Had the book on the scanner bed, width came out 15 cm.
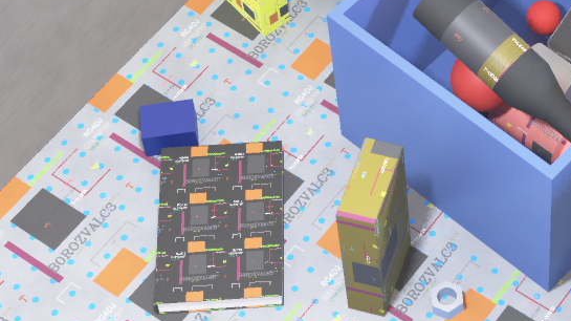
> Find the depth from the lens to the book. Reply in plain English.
Relative to the camera, the book sits at a depth of 232 cm.
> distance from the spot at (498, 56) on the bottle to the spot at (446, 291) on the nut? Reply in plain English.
The direct distance between the spot at (498, 56) on the bottle and the spot at (446, 291) on the nut works out to 29 cm.
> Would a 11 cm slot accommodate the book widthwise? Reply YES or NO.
NO.
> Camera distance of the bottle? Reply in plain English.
The range from the camera to the bottle is 225 cm.
